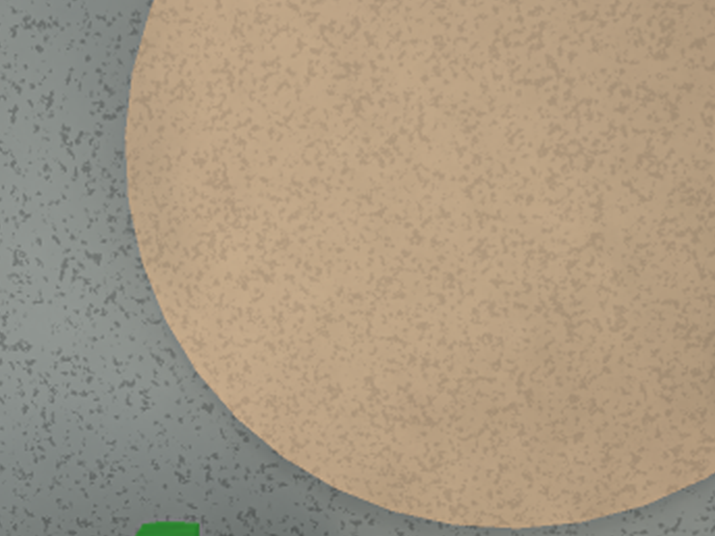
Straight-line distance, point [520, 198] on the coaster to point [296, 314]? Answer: about 3.3 centimeters
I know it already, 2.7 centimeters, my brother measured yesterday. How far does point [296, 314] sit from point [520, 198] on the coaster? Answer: 2.7 centimeters
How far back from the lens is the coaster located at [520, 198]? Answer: about 9.7 centimeters
